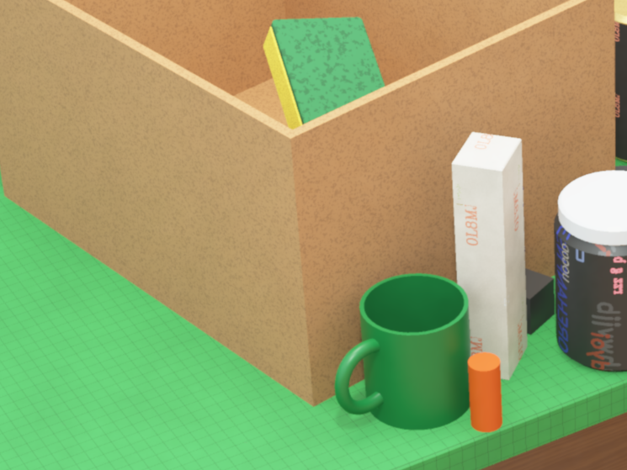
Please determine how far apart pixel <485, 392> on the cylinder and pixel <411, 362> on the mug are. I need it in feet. around 0.2 ft
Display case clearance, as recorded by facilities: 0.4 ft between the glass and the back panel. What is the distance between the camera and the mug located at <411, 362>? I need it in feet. around 5.4 ft
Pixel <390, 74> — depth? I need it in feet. around 6.6 ft
